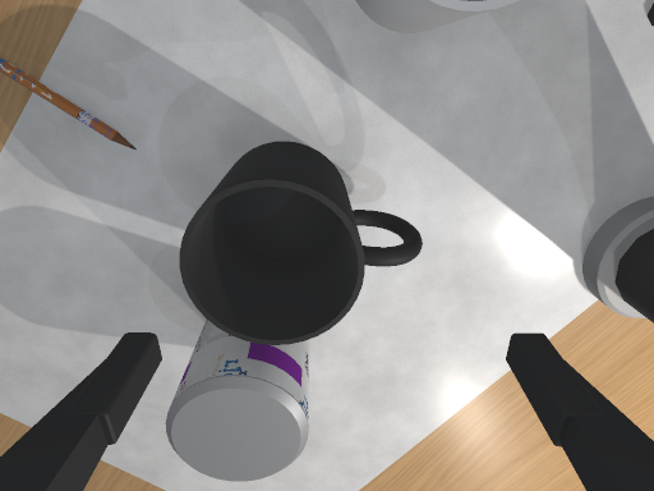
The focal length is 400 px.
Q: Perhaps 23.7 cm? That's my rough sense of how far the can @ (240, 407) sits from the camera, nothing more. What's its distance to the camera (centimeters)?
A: about 20 cm
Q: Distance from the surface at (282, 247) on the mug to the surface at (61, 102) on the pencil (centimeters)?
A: about 15.7 cm
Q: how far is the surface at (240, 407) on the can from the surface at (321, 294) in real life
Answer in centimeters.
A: about 7.1 cm
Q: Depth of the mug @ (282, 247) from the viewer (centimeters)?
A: about 28.2 cm
